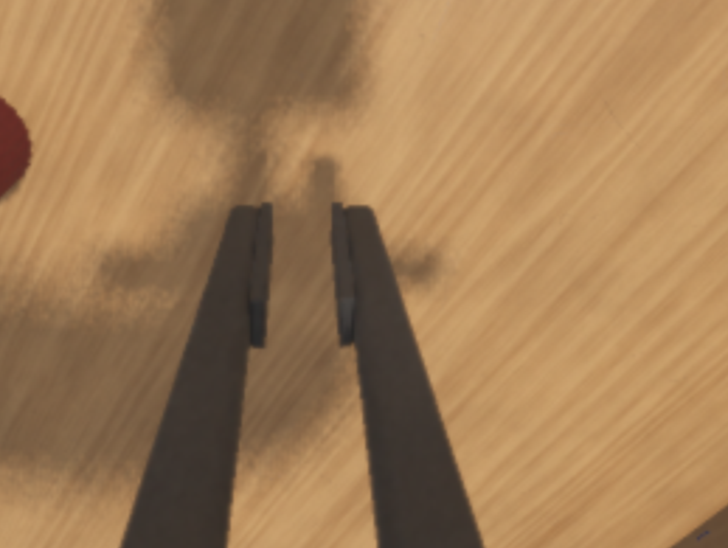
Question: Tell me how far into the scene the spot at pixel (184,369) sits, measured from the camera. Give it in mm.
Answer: 81 mm

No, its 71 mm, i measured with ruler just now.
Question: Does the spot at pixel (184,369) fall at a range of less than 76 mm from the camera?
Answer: Yes

